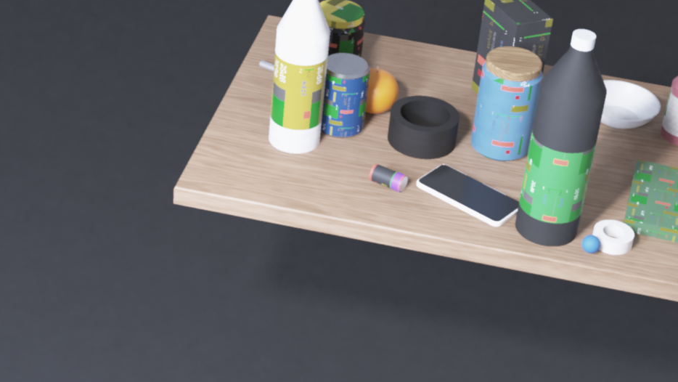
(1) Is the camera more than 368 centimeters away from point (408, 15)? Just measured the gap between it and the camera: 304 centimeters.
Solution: No.
